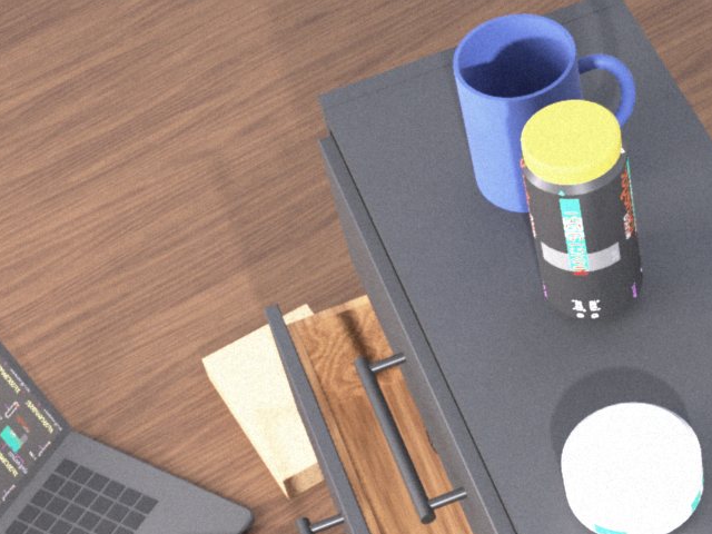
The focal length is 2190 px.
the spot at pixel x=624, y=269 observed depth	4.7 feet.
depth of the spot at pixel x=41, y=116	7.9 feet.
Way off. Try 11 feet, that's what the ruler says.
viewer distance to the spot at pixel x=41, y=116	11 feet.
